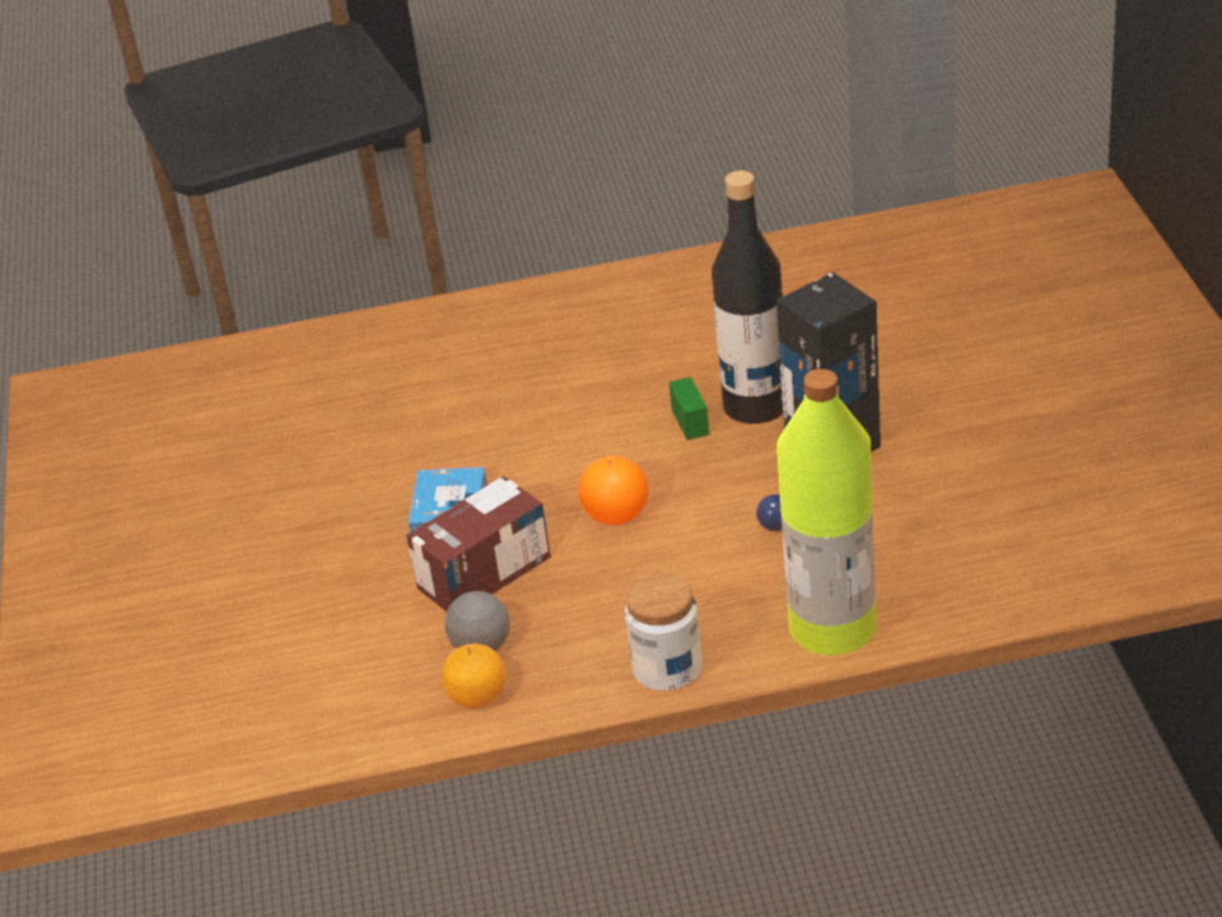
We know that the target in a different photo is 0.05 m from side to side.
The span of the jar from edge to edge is 0.07 m.
